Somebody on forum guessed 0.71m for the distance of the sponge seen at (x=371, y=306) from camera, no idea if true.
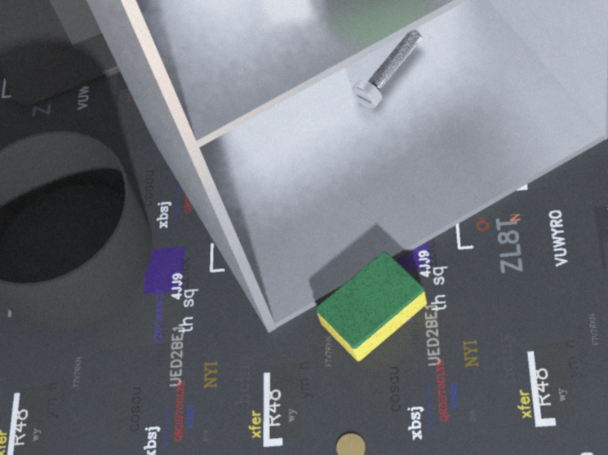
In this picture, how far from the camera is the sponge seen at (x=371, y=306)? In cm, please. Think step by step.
True size: about 9.0 cm
Edges: (334, 337), (408, 273)
Size in the image = sqrt((408 - 334)^2 + (337 - 273)^2) = 98 px
Focal length: about 1350 px
Depth = focal length * true size / size in the image = 1350 * 9.0 / 98 = 124.0 cm
